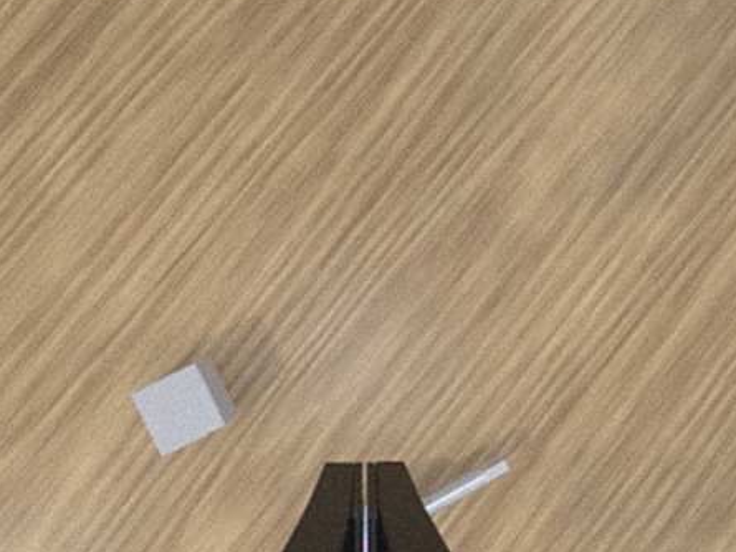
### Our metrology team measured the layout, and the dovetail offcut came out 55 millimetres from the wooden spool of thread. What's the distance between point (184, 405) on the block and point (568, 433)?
151 millimetres

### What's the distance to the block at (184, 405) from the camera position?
206 millimetres

